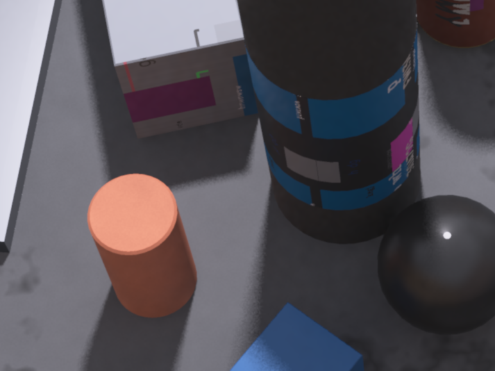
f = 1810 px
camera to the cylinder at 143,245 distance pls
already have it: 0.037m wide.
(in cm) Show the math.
Physical size ≈ 3.7 cm, as given
Edge pixels: (103, 262), (184, 229)
Size in pixels = √((184 - 103)² + (262 - 229)²) = 87 px
Depth = focal length · physical size / size in pixels = 1810 · 3.7 / 87 = 77.0 cm
